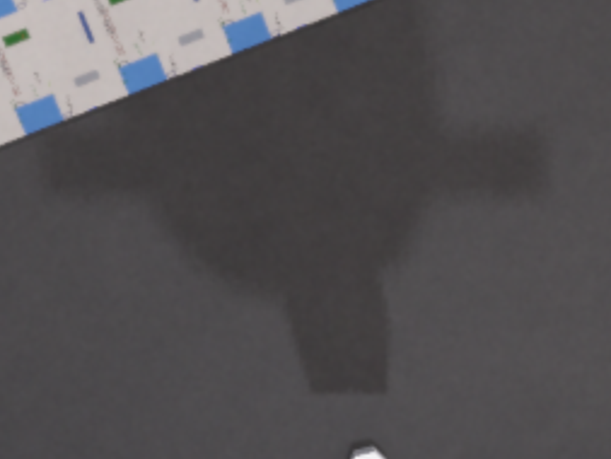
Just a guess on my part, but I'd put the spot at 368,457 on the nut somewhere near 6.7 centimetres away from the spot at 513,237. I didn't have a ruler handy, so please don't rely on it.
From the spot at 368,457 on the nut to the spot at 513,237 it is 7.1 centimetres.
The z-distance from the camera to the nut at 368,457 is 17.2 centimetres.
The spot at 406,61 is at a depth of 17.1 centimetres.
